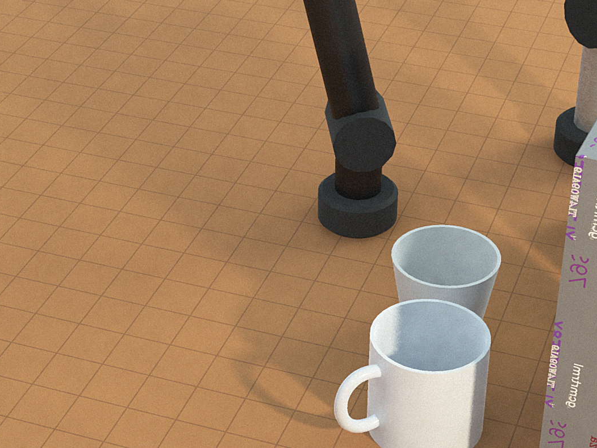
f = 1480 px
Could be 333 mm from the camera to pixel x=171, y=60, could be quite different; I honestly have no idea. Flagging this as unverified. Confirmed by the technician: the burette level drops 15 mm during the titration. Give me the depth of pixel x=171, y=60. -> 1672 mm
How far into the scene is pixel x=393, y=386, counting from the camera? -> 1101 mm
